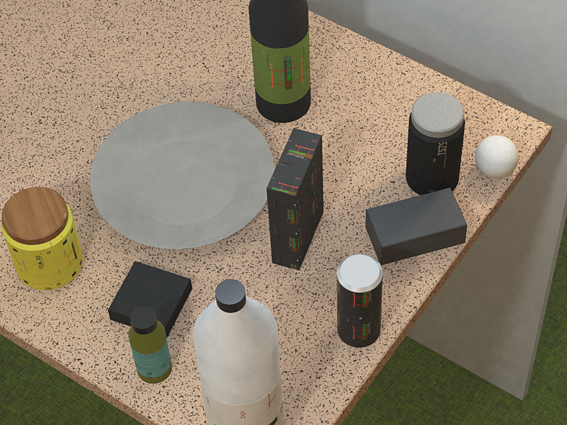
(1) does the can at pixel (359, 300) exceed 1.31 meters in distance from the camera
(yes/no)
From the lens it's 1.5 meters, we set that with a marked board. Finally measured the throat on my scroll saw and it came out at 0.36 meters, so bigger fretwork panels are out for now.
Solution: yes
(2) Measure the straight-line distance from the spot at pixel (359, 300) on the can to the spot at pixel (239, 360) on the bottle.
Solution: about 0.22 meters
